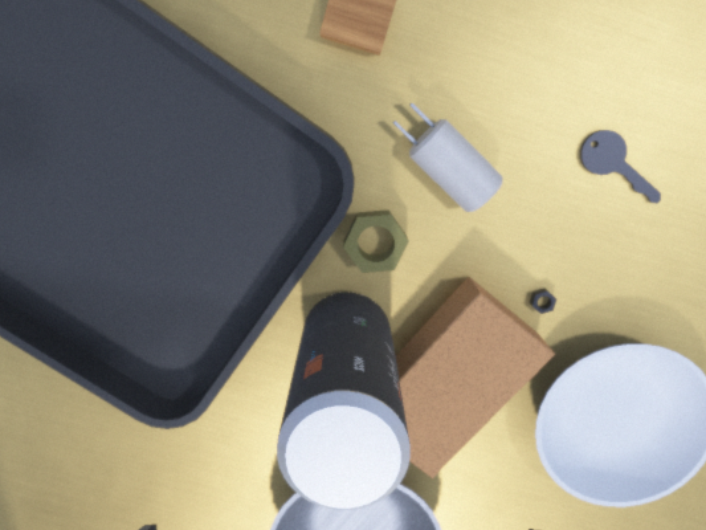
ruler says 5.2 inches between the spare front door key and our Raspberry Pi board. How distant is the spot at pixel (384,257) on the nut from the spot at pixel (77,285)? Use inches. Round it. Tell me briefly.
Approximately 7 inches.
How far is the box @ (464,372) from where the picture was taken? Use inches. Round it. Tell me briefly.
That's 13 inches.
